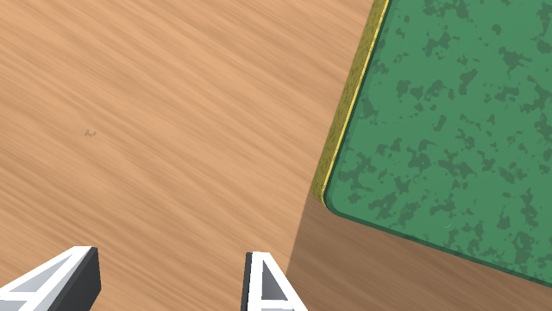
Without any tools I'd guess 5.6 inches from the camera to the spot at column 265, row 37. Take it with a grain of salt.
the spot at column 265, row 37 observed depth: 4.7 inches
